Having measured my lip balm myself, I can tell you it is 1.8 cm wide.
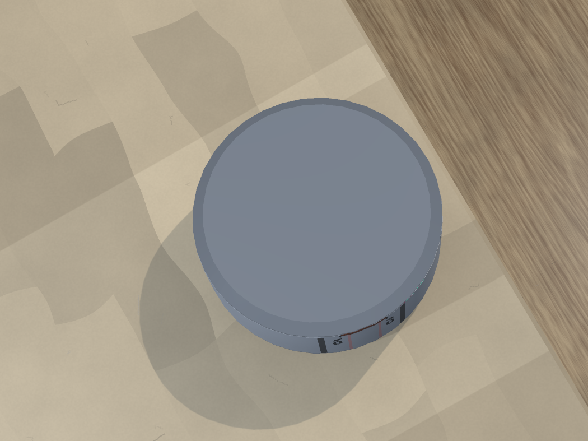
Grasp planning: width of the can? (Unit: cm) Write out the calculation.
Depth ≈ 50.1 cm
Edge pixels: (204, 271), (436, 178)
Apparent size = √((436 - 204)² + (271 - 178)²) = 250 px
Focal length ≈ 1480 px
True size = depth × apparent size / focal length = 50.1 × 250 / 1480 = 8.5 cm
